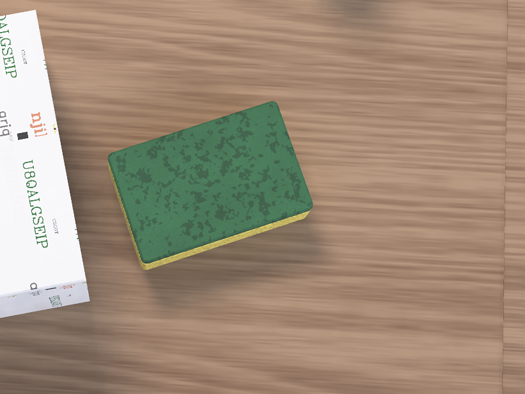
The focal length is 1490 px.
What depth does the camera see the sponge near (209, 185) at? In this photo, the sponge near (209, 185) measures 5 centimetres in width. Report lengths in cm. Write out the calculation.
Physical span = 5.0 cm (given)
Opposite edges: (191, 127), (229, 242)
Span in pixels = √((229 - 191)² + (242 - 127)²) = 121 px
Distance = focal length · physical span / span in pixels = 1490 · 5.0 / 121 = 61.6 cm
